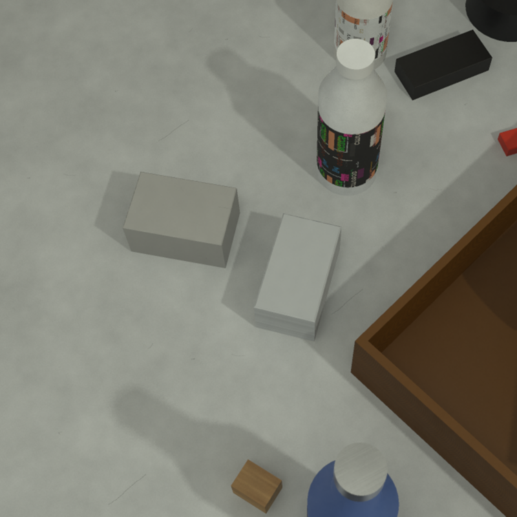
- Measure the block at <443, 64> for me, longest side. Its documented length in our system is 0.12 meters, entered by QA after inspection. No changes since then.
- 0.12 meters.
